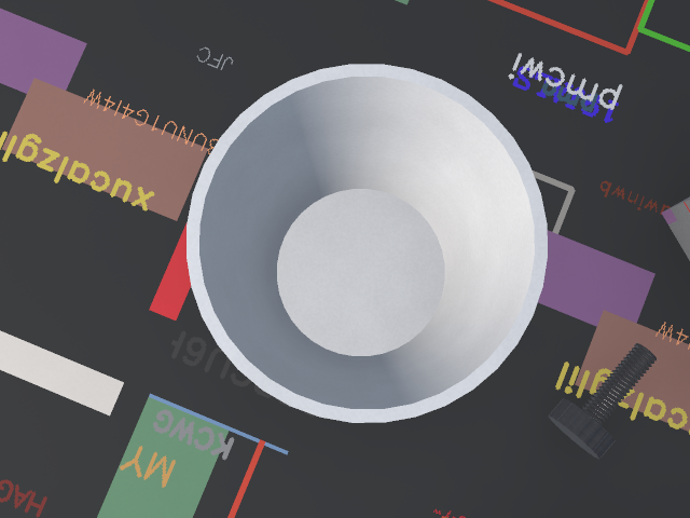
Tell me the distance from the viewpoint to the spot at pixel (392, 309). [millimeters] Estimated at 303 millimetres.
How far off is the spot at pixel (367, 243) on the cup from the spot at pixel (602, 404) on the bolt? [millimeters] The distance is about 85 millimetres.
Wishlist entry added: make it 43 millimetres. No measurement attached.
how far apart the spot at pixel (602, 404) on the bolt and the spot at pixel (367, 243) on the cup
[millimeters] It's about 85 millimetres.
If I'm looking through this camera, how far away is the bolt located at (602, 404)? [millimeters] Roughly 292 millimetres.
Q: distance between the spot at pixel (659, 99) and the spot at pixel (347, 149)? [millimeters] Just about 109 millimetres.
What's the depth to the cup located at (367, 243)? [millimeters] It's 305 millimetres away.
